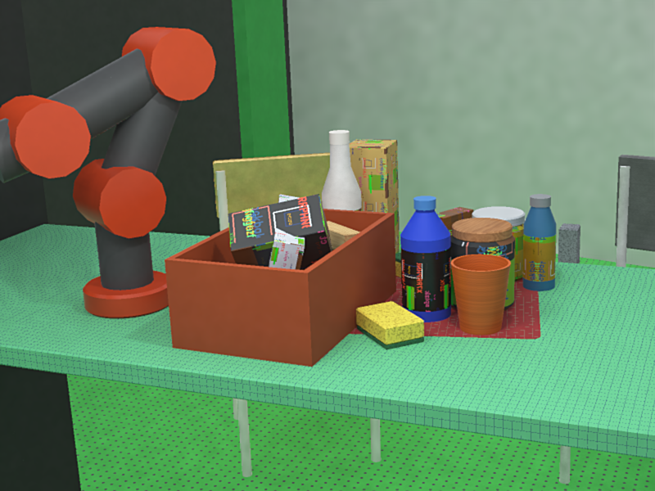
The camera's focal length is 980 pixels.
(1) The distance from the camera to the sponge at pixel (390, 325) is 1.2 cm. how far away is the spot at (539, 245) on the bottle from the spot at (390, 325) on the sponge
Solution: Around 0.3 meters.
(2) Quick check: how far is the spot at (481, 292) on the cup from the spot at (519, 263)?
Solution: Around 0.24 meters.
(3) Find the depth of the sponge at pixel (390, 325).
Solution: I think there's been a mix-up: it looks like 1.23 meters, not 1.2 cm.
